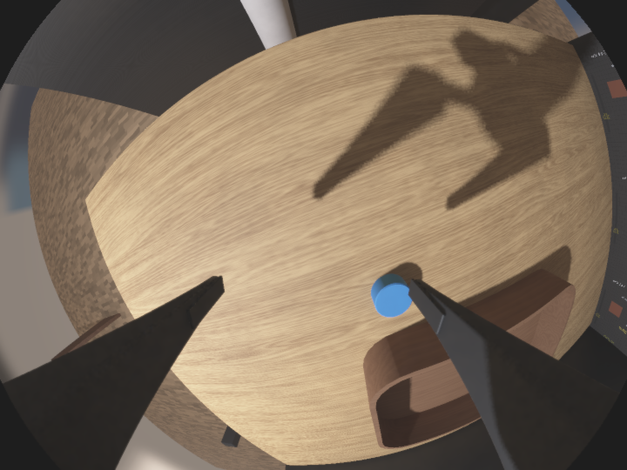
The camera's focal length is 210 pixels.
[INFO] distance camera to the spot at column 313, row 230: 7.4 inches
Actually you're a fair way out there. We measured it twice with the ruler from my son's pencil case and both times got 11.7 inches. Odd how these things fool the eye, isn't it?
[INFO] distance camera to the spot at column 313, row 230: 11.7 inches
